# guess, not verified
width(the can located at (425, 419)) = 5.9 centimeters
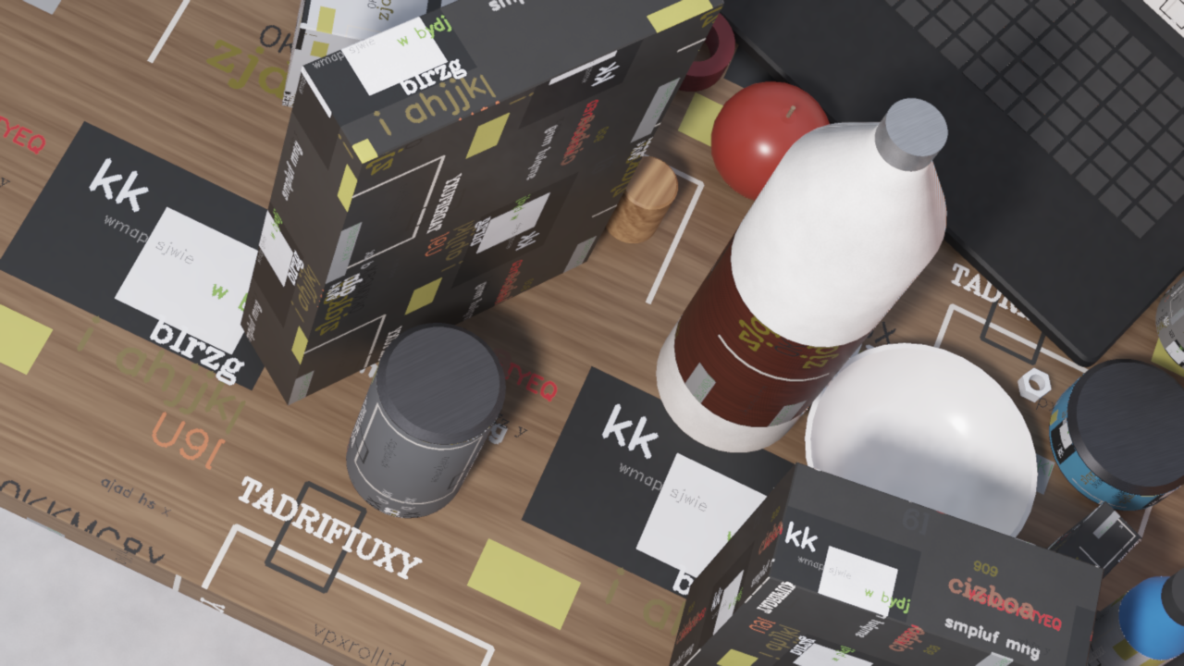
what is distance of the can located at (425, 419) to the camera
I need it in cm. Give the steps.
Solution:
Actual size ~ 6.4 cm
Endpoints: (367, 392), (480, 448)
Size in the image = sqrt((480 - 367)**2 + (448 - 392)**2) = 126 px
Focal length ~ 2430 px
Distance from the camera = focal length * actual size / size in the image = 2430 * 6.4 / 126 = 123.4 cm
